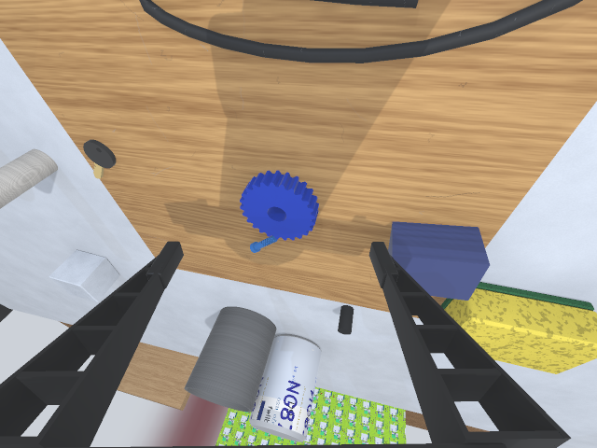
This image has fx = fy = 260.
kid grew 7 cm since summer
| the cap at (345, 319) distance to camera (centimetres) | 27 |
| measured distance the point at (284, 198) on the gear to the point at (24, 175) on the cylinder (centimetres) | 21 |
